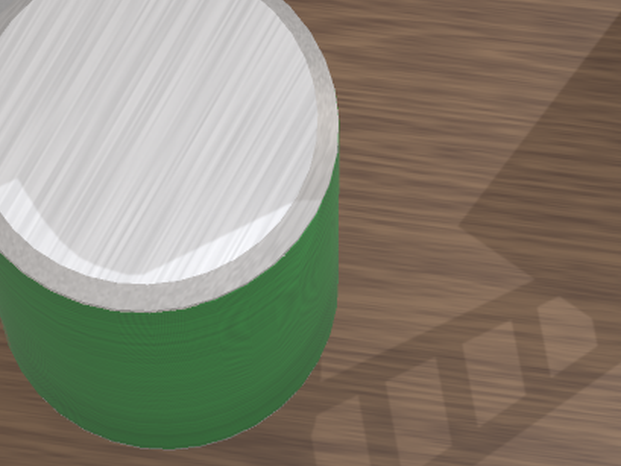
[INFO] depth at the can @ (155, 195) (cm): 70
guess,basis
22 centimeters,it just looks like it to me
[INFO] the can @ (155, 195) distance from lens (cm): 70
